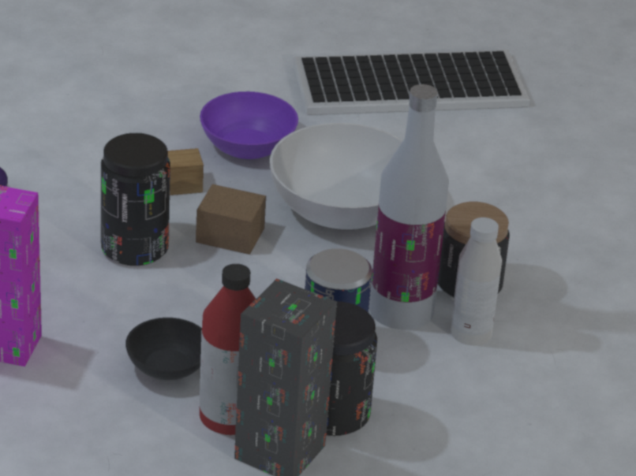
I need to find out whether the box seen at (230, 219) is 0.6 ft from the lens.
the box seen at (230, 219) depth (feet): 8.3
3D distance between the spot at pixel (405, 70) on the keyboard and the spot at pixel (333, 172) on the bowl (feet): 0.9
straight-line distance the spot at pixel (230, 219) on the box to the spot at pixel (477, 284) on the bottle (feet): 1.1
